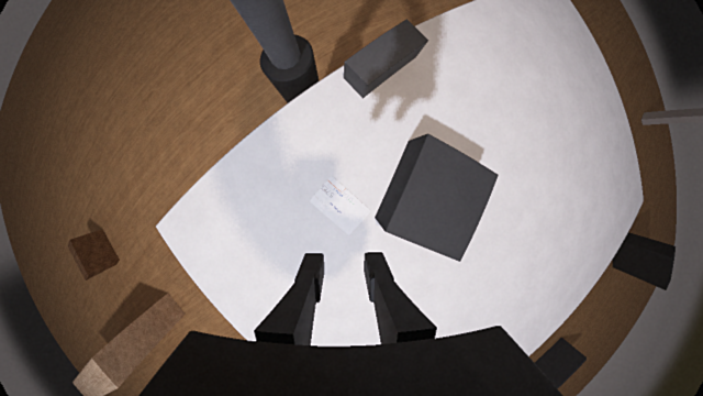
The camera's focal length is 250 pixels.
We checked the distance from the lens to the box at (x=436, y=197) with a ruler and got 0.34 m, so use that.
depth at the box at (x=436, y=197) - 0.34 m.
